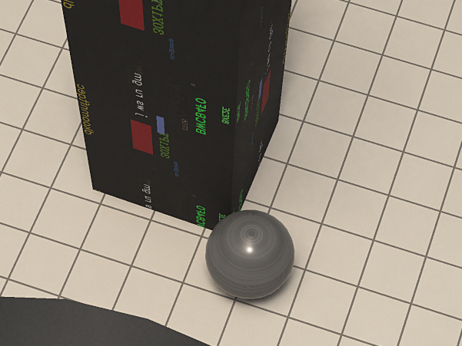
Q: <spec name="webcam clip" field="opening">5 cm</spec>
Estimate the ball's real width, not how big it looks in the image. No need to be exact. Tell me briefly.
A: Edge to edge, the ball spans 4 cm.
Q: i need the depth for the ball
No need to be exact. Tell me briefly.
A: The ball sits 51 cm from the camera.
